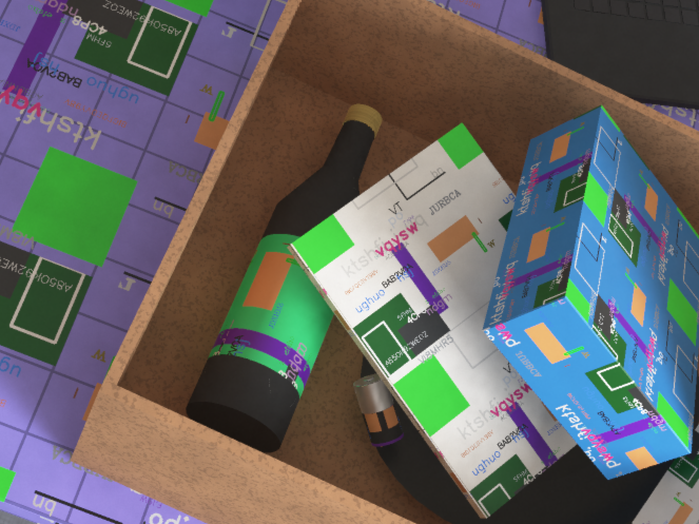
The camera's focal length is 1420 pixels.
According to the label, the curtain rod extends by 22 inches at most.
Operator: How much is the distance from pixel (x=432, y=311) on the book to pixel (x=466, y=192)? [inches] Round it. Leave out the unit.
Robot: 4
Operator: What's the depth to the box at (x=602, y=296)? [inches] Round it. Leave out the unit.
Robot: 38
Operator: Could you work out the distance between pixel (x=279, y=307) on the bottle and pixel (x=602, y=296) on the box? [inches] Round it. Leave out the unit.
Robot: 10
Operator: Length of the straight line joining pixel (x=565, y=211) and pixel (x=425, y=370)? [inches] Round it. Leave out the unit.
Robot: 6
